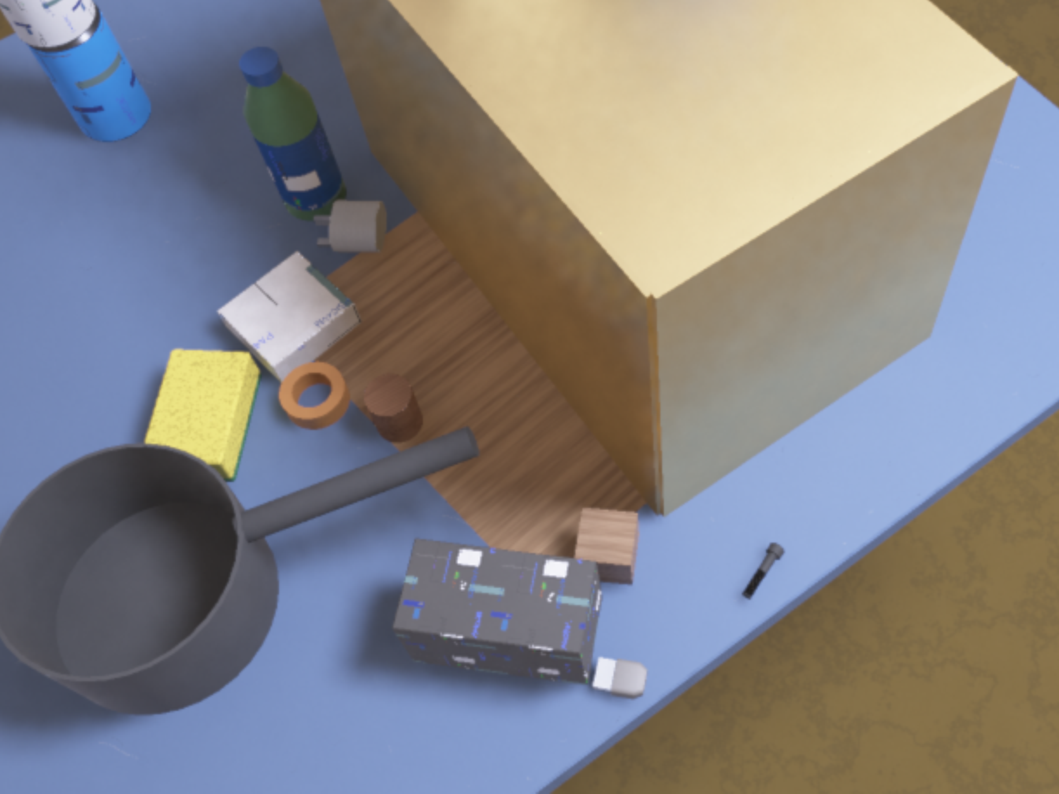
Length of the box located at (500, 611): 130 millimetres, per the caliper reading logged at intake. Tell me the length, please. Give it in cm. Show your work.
Actual span = 13.0 cm, as given
There's nothing to calculate: the length is 13.0 cm.
